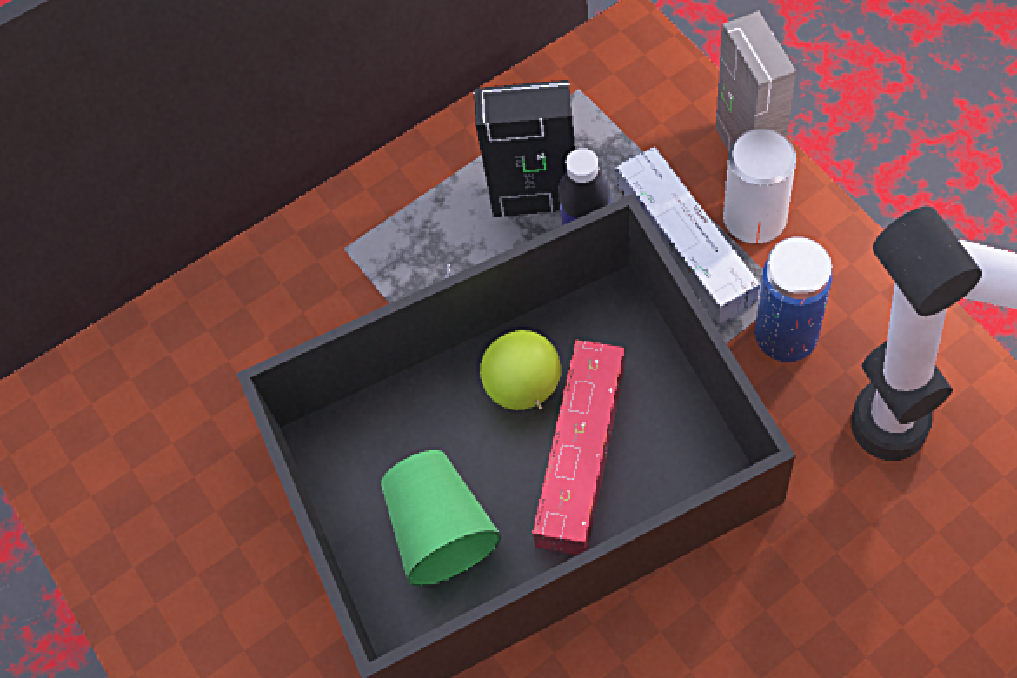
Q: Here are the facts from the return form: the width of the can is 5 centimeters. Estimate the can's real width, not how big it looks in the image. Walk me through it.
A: Real size = 5.0 cm, as given
There's nothing to calculate: the width is 5.0 cm.
